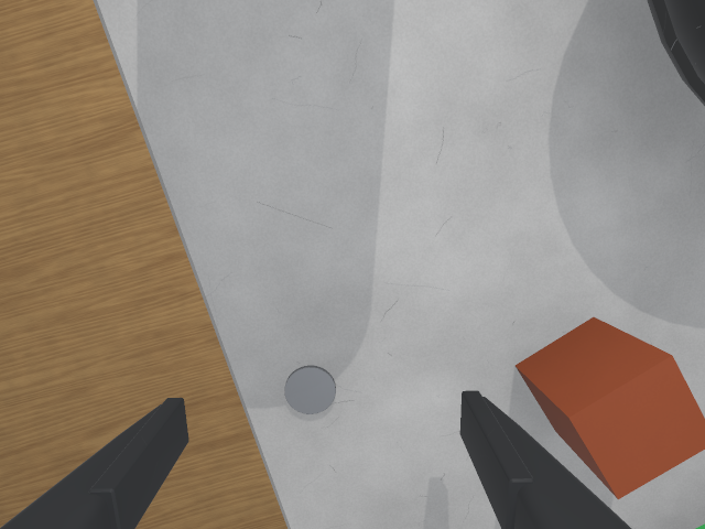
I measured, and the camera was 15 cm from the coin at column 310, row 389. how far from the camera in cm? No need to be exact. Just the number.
15
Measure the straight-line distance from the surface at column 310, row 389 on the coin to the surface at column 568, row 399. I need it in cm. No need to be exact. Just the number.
9
